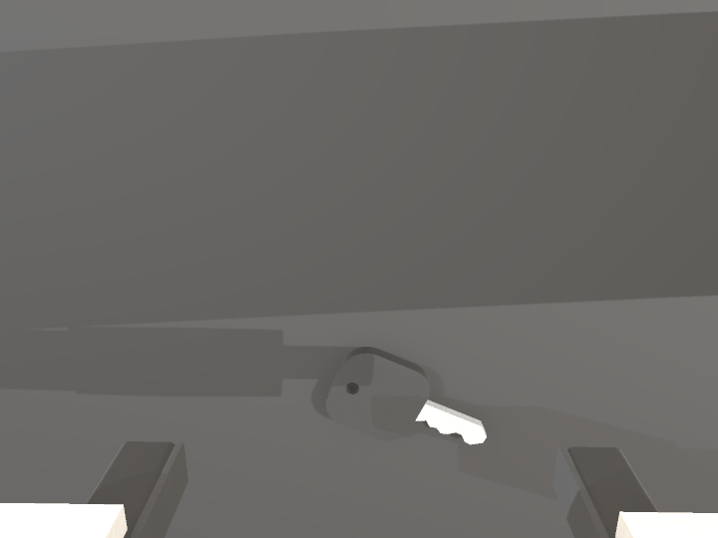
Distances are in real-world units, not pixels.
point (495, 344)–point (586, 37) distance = 82 mm
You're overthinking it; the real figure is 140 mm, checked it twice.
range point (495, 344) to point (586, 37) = 140 mm
